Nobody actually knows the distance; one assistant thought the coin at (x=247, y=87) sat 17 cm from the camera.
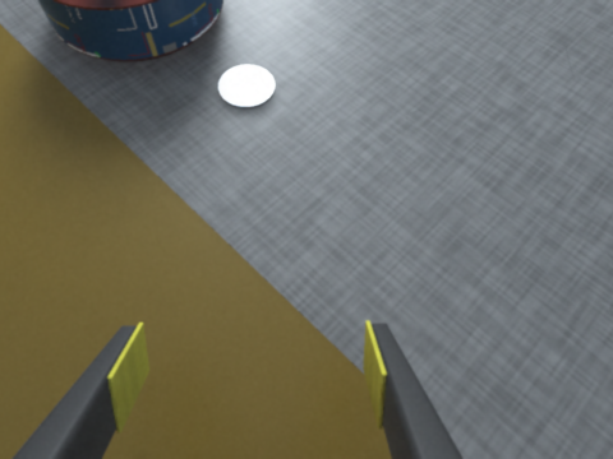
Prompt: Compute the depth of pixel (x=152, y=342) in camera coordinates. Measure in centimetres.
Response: 15 cm

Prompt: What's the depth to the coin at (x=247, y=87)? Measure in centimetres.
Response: 20.2 cm

